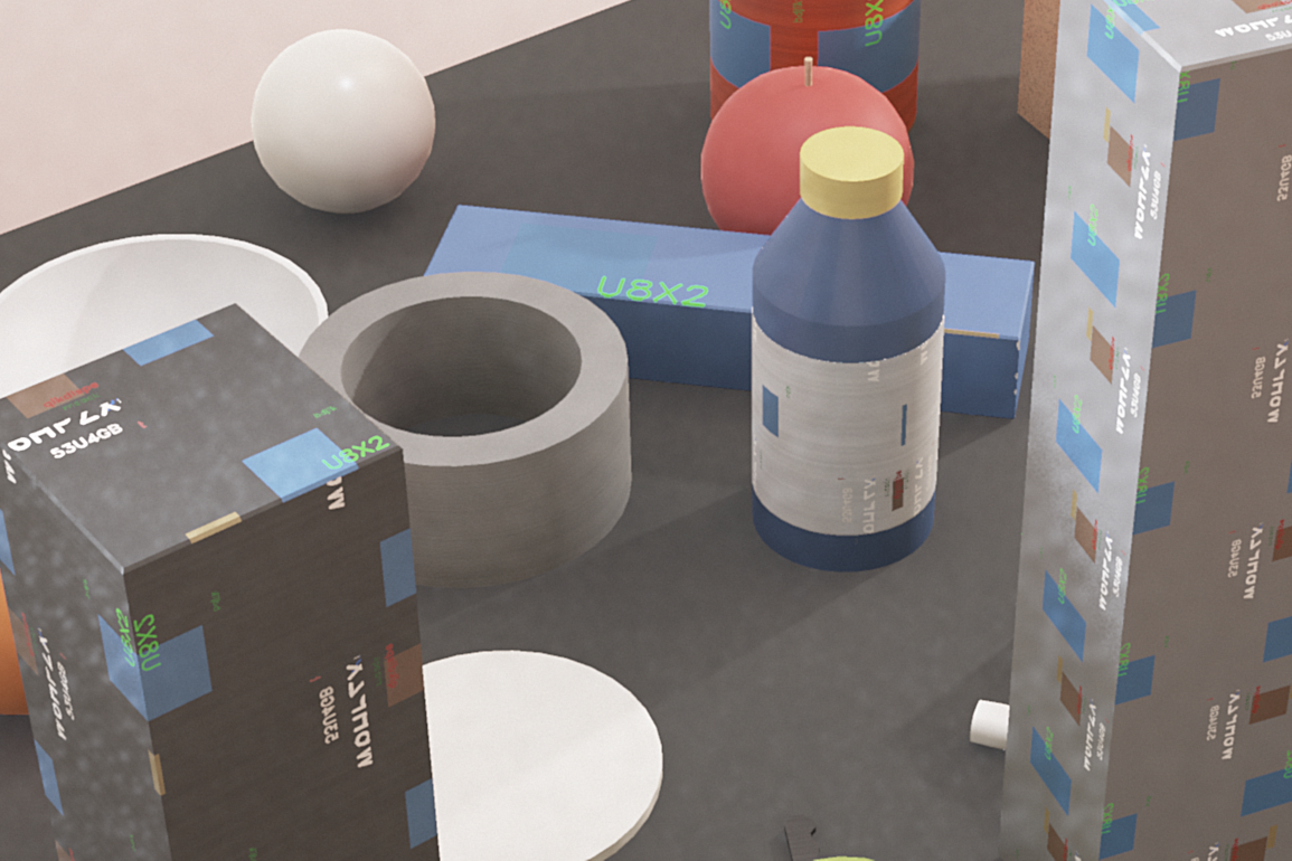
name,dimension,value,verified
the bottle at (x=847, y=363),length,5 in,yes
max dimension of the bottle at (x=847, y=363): 5 in
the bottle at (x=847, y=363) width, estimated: 2 in
